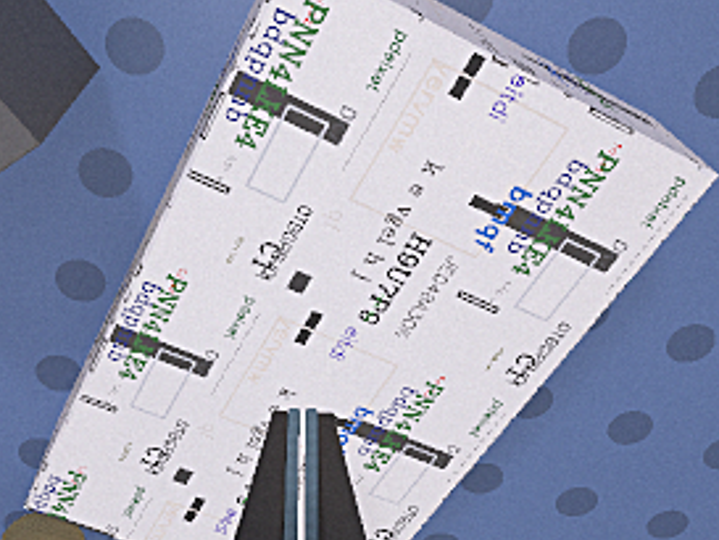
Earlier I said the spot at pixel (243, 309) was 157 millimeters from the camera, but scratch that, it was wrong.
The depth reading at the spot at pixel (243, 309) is 129 millimeters.
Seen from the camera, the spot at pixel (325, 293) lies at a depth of 129 millimeters.
